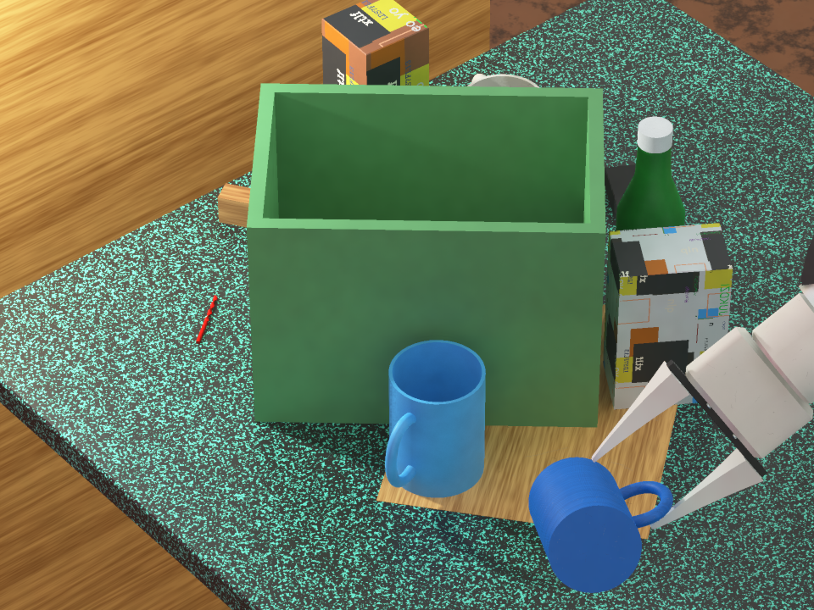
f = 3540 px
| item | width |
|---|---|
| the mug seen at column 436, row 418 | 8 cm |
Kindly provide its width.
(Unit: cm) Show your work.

Actual size = 8.0 cm, as given
Answer: 8.0 cm
